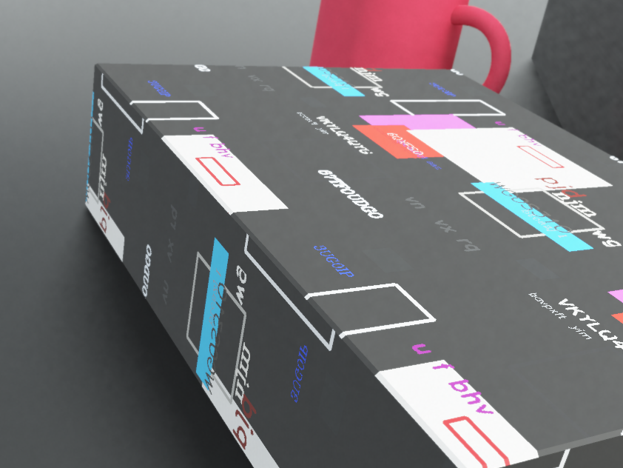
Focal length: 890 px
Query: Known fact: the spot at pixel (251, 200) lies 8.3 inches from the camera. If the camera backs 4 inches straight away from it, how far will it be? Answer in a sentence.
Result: It works out to 12.3 inches.
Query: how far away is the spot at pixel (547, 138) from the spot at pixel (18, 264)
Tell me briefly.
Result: Straight line: 6.8 inches.
